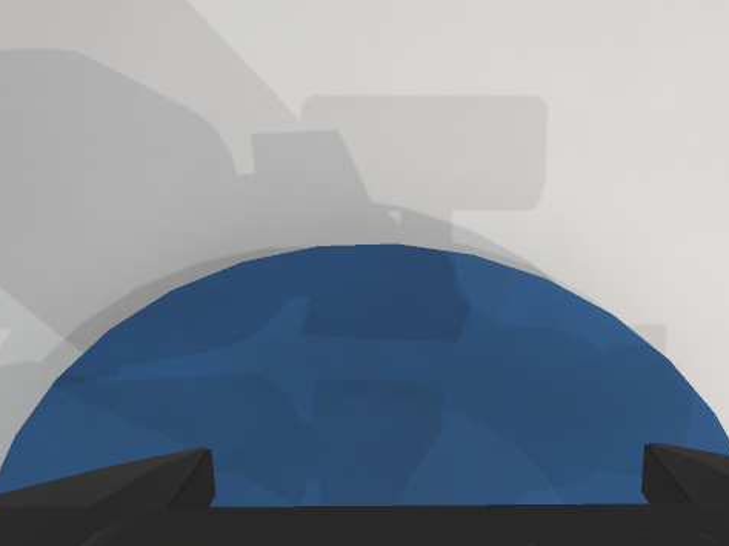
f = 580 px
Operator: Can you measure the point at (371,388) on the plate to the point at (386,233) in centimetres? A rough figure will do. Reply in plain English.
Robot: About 5 centimeters, straight-line.
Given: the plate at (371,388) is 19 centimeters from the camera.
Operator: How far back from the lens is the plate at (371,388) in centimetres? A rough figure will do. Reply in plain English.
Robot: 19 centimeters, going by the figure you gave.
